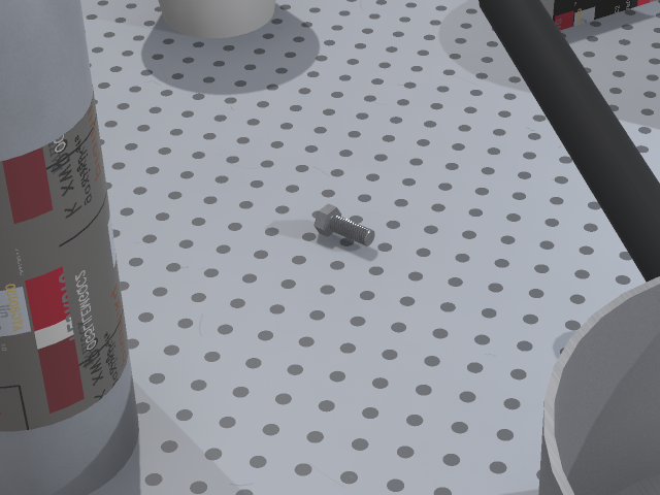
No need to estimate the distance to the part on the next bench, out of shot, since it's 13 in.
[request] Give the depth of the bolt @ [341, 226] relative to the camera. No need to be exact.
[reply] 25 in
